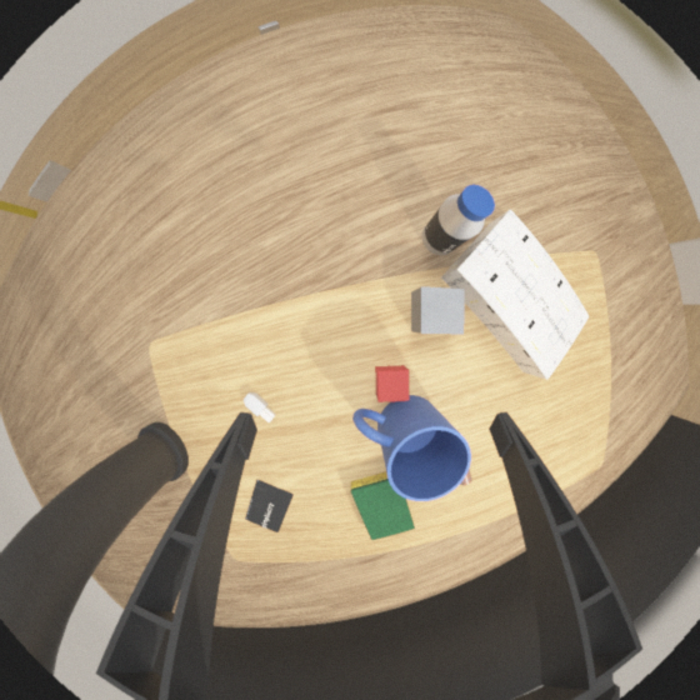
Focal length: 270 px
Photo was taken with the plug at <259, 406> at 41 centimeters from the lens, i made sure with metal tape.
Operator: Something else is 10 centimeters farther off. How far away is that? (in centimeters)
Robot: It works out to 51 centimeters.
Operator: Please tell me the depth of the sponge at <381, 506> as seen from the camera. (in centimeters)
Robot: The depth is 41 centimeters.
